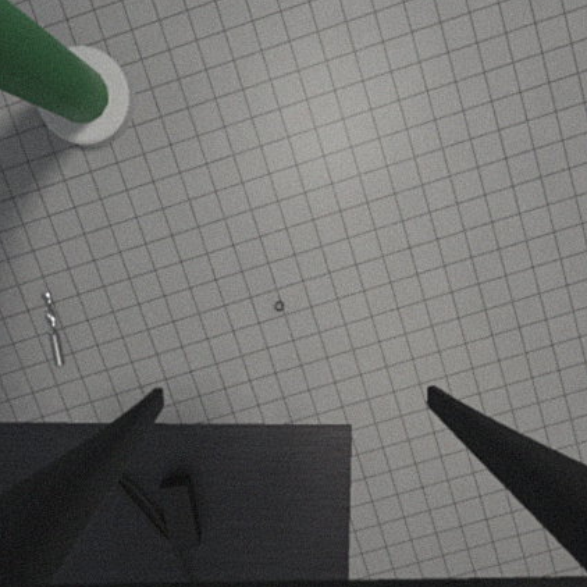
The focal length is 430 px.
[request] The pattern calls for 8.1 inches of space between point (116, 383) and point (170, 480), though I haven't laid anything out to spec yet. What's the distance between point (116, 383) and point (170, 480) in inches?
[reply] approximately 4.8 inches
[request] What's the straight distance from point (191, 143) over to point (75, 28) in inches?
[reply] approximately 6.1 inches
